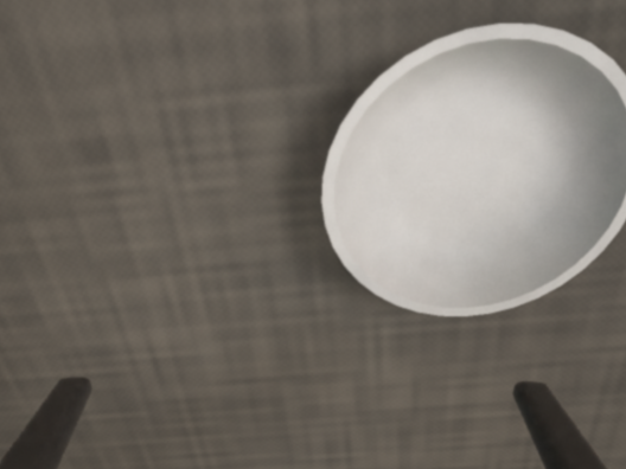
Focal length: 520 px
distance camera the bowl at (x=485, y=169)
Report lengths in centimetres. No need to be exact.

15 cm

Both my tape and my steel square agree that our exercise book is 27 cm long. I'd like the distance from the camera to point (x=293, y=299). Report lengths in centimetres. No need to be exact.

17 cm

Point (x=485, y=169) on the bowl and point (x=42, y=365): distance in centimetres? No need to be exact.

16 cm

